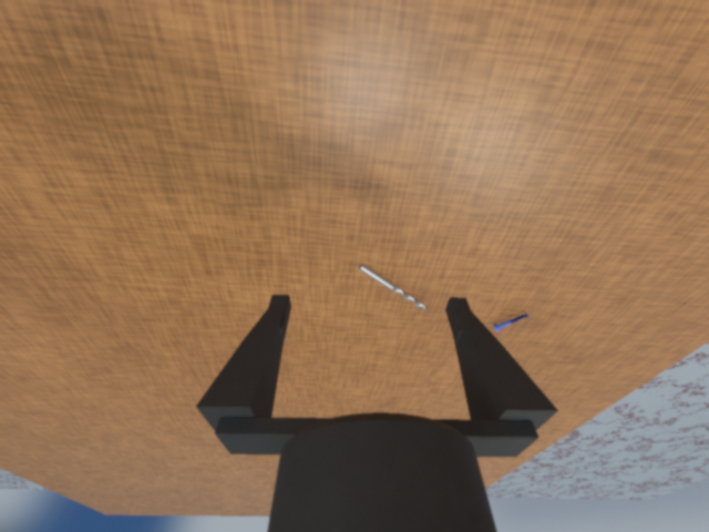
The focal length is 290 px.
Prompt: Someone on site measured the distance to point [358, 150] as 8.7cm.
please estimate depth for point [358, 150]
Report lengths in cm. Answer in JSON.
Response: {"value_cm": 8.7}

